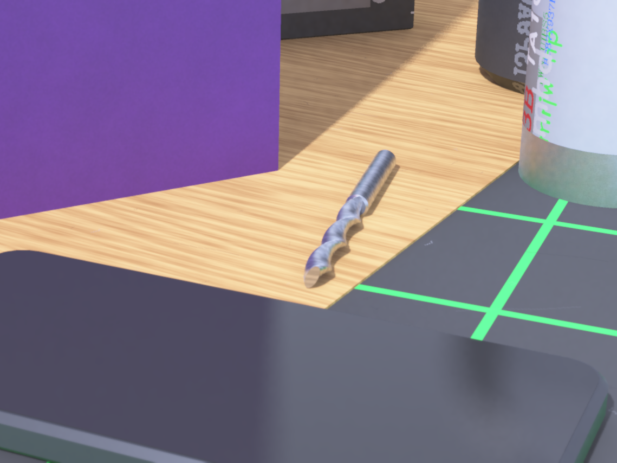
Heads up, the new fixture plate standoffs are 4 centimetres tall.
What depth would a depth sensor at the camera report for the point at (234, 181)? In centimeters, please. 40.5 cm
